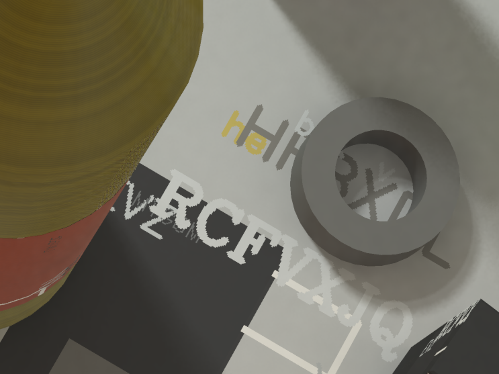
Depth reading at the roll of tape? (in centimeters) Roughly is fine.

It's roughly 92 centimeters from the lens.

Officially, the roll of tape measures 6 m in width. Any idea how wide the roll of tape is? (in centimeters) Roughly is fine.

That 6 m doesn't fit this picture. I'd estimate 6 centimeters.

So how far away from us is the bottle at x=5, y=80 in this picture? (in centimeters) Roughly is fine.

Roughly 65 centimeters.

